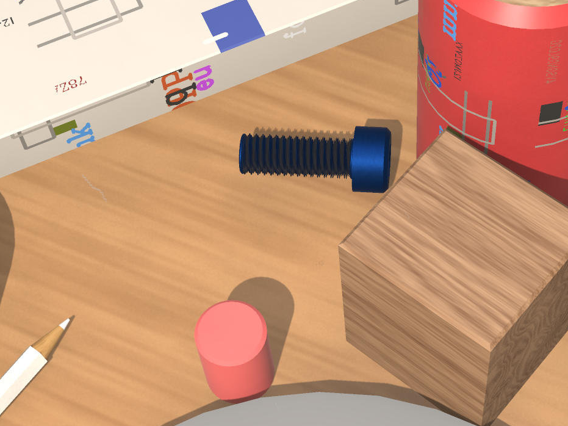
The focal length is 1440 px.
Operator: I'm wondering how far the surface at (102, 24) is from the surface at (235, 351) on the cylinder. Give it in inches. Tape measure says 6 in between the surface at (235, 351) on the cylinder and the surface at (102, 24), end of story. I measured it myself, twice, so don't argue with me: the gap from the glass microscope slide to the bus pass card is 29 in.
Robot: 6 in
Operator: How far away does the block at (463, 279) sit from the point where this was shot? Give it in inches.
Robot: 17 in
